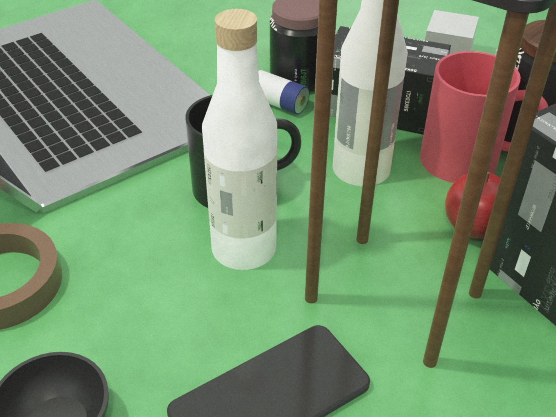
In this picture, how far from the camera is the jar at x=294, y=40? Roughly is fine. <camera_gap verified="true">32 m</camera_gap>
32 m can't be right. It looks like about 32 inches.

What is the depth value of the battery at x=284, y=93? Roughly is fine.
32 inches.

